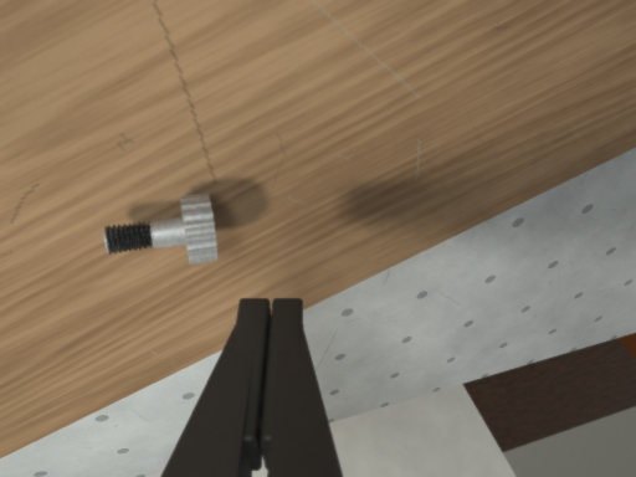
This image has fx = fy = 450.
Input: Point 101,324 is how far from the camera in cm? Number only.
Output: 15.6
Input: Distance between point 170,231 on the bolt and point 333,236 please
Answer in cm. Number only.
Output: 6
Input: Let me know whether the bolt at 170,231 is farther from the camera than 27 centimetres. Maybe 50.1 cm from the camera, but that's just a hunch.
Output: nope
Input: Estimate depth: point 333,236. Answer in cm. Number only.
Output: 16.1
